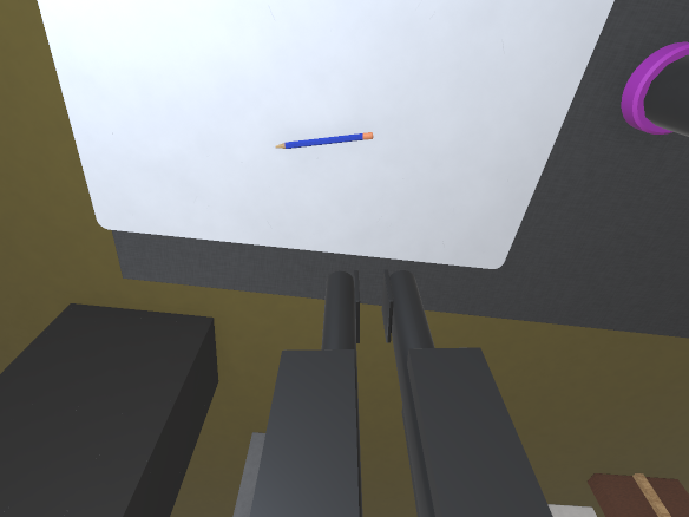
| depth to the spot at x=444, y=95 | 40 centimeters |
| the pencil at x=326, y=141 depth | 42 centimeters |
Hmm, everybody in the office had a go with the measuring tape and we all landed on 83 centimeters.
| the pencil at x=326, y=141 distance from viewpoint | 83 centimeters |
